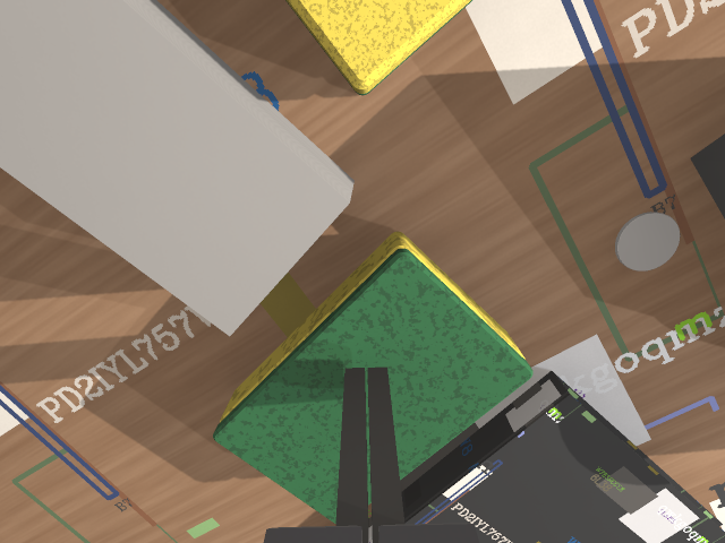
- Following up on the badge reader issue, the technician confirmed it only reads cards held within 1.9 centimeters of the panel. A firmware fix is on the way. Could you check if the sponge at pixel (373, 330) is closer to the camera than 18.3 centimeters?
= yes
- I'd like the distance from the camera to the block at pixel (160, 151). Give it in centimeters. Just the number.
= 9.6
